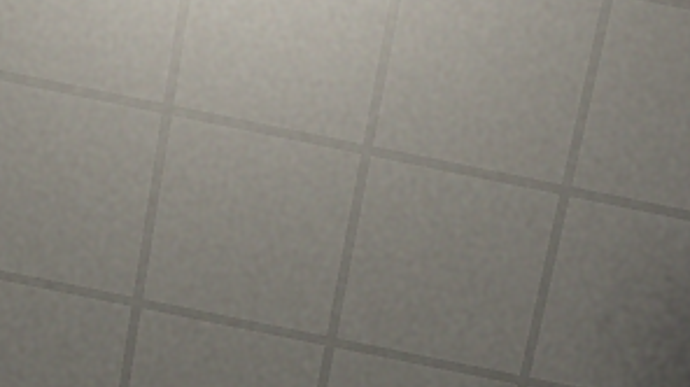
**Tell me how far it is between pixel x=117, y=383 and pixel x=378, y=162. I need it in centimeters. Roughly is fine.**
The straight-line distance between pixel x=117, y=383 and pixel x=378, y=162 is 8 centimetres.

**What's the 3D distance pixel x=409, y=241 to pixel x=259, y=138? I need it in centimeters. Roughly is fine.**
In the real scene, pixel x=409, y=241 and pixel x=259, y=138 are separated by 4 centimetres, point to point.

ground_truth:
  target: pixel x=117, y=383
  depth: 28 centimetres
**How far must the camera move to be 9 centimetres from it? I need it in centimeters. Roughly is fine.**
That comes to 19 centimetres.

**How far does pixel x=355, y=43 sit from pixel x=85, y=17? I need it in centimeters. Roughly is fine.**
The direct distance between pixel x=85, y=17 and pixel x=355, y=43 works out to 6 centimetres.

